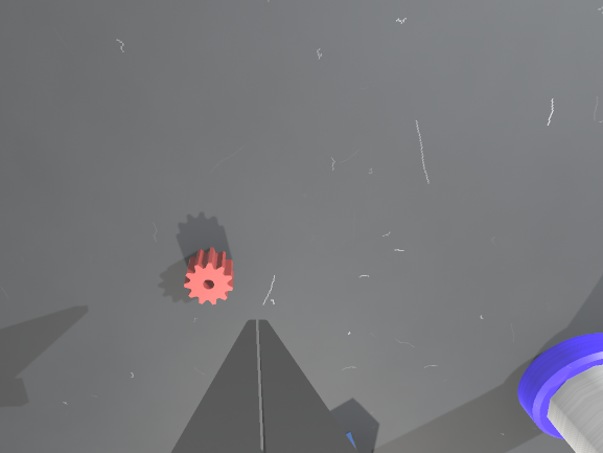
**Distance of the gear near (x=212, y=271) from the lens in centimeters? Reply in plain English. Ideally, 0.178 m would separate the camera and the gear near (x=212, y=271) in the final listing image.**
The depth at the gear near (x=212, y=271) is 22.7 centimetres.

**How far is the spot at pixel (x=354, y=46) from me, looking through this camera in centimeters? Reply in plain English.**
In camera coordinates, the spot at pixel (x=354, y=46) has a depth of 20.8 centimetres.

